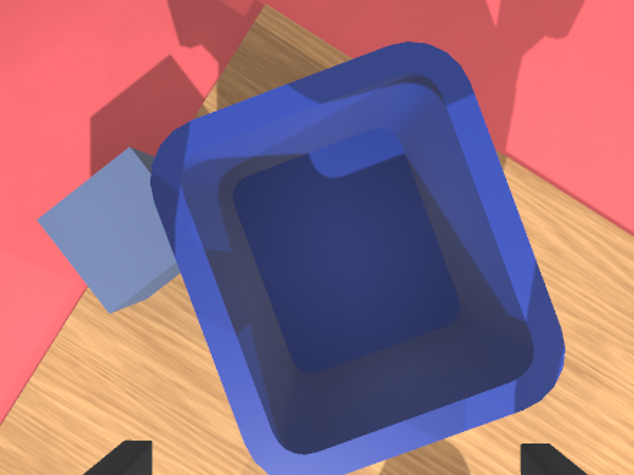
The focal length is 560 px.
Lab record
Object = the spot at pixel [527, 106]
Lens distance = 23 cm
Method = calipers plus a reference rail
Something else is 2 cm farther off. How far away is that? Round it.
25 cm
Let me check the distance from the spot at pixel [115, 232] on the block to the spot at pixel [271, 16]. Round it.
11 cm
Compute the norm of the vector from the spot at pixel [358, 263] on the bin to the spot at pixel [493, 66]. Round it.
10 cm
